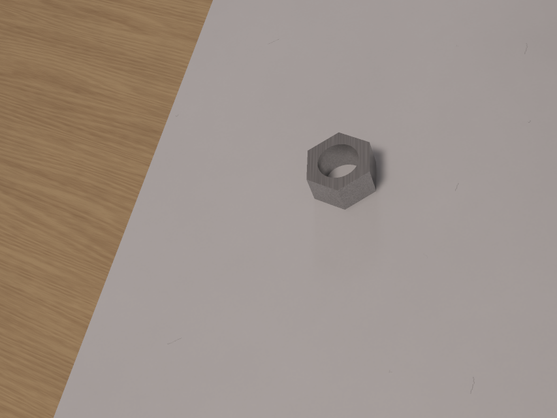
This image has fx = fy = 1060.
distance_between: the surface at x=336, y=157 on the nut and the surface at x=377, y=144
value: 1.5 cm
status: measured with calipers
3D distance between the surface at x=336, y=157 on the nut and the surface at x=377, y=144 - 1.5 cm
